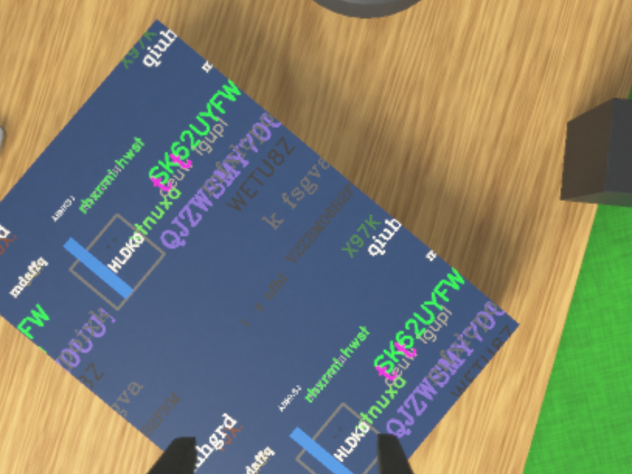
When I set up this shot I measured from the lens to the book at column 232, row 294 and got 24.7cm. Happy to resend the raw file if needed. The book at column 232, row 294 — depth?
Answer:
24.7cm.
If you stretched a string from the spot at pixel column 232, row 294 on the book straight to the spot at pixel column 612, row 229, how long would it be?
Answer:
18.6cm.
